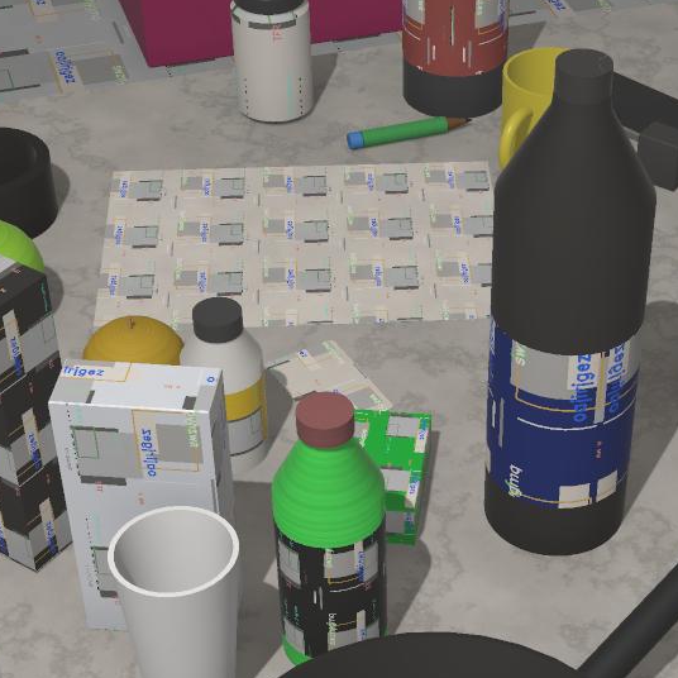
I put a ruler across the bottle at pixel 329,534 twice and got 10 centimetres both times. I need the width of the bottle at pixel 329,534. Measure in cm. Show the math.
Actual span ~ 10.0 cm (as stated)
There's nothing to calculate: the width is 10.0 cm.
